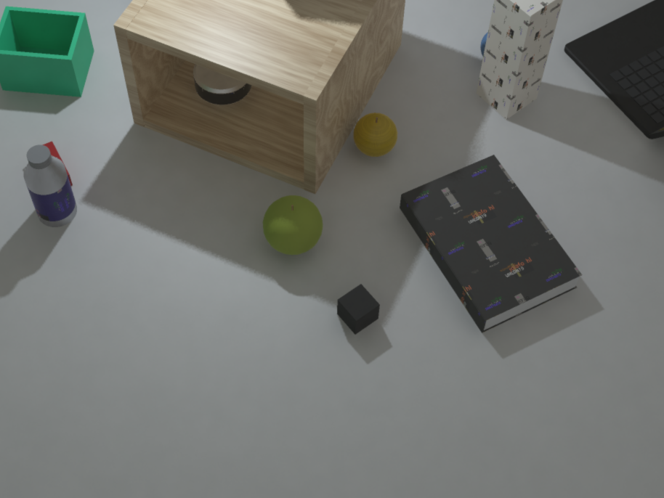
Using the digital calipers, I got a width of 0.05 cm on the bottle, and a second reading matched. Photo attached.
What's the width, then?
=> Roughly 0.05 m. The 0.05 cm figure must have the wrong number or unit.
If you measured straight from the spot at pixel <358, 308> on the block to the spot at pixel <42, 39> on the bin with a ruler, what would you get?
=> Approx. 0.67 m.
